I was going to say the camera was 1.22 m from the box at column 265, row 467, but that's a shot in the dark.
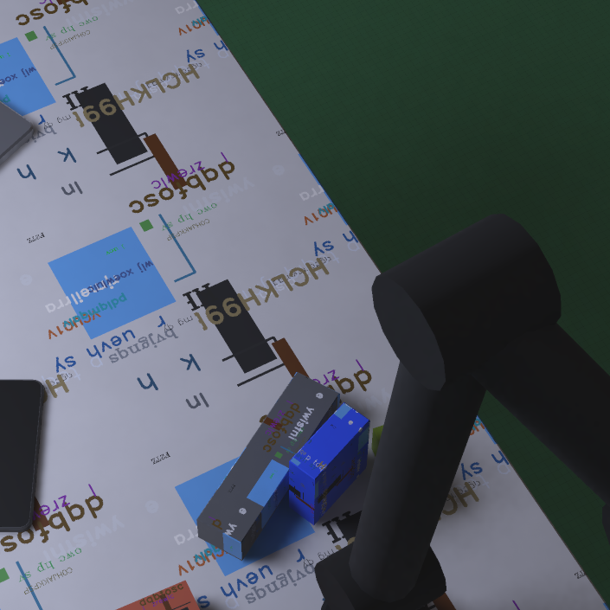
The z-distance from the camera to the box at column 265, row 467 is 1.55 m.
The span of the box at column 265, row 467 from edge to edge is 0.05 m.
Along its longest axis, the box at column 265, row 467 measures 0.17 m.
